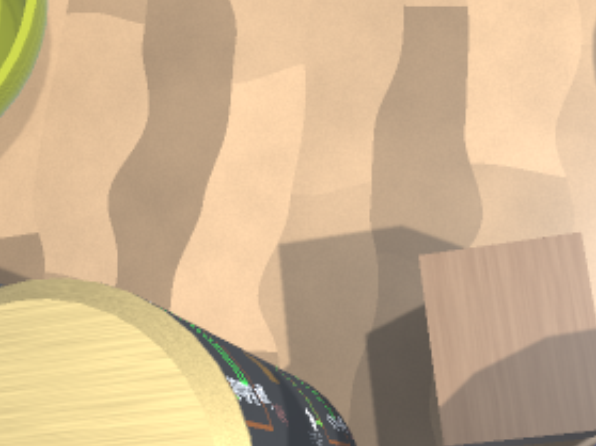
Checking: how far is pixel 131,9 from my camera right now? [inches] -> about 11 in
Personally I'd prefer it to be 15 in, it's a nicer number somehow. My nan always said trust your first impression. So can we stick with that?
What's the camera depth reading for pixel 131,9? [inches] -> about 11 in
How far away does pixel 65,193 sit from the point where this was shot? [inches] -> about 11 in
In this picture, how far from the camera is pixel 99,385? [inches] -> about 5 in
